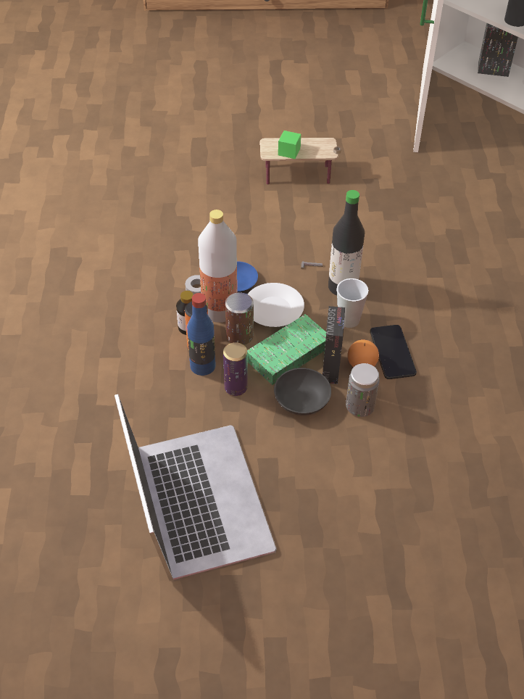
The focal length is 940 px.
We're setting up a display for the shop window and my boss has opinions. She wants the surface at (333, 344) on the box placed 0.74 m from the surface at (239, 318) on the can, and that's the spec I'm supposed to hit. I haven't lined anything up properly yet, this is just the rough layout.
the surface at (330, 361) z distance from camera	2.12 m
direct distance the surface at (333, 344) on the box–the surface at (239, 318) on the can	0.24 m
